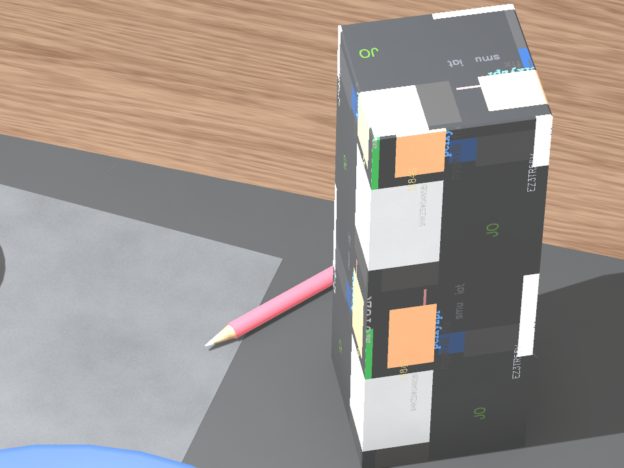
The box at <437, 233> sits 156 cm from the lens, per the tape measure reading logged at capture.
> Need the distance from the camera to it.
156 cm
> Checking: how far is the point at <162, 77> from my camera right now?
305 cm
